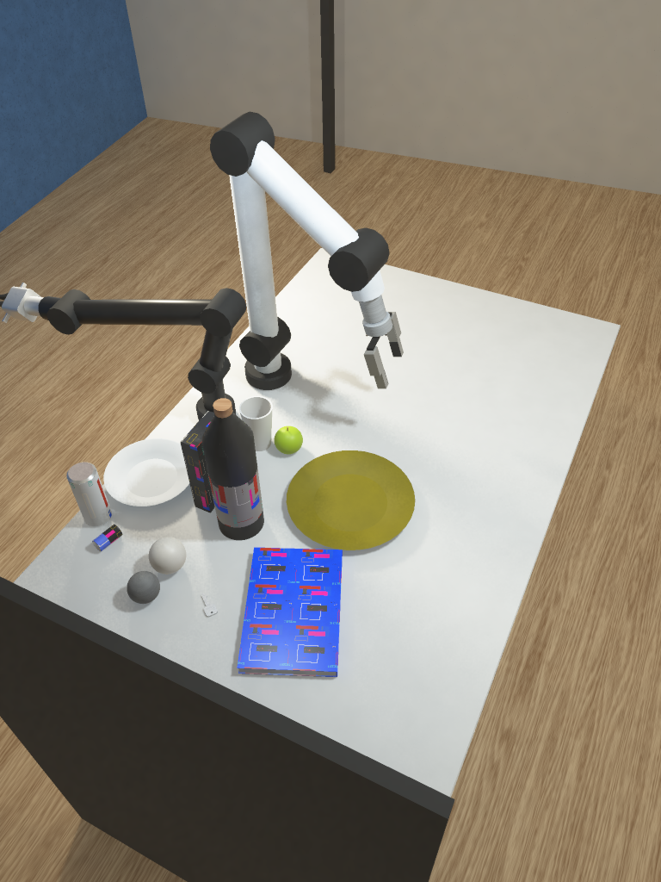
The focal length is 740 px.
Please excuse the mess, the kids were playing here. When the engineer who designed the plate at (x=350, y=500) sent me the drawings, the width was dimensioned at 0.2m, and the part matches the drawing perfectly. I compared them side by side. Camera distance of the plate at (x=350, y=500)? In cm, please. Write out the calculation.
Actual size = 20.0 cm (given)
Edge pixels: (287, 500), (414, 500)
Size in the image = 414 - 287 = 127 px
Distance from the camera = focal length × actual size / size in the image = 740 × 20.0 / 127 = 116.5 cm
